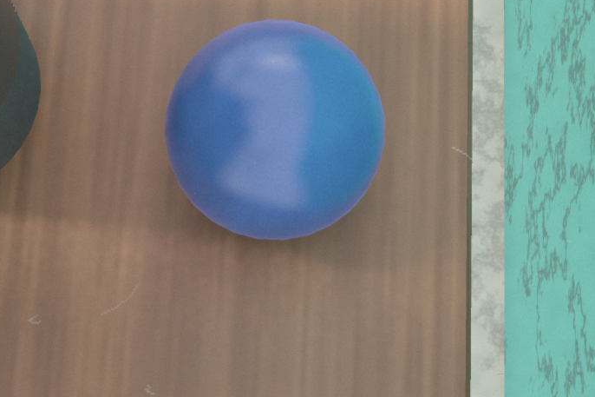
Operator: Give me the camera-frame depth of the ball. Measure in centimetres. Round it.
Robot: 36
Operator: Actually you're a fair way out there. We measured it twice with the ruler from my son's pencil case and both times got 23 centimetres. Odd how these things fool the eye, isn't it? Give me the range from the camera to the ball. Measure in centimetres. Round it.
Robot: 23
